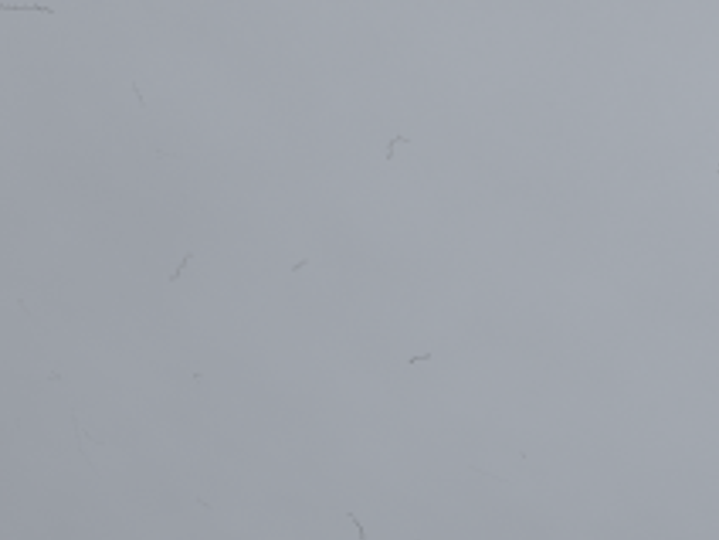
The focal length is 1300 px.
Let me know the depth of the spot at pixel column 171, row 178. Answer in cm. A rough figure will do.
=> 20
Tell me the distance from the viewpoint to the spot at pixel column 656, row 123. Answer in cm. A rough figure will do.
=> 16
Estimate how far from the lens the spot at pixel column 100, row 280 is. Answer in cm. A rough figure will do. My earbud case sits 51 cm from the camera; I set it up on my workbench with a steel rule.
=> 23
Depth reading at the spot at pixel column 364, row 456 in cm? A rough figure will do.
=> 23
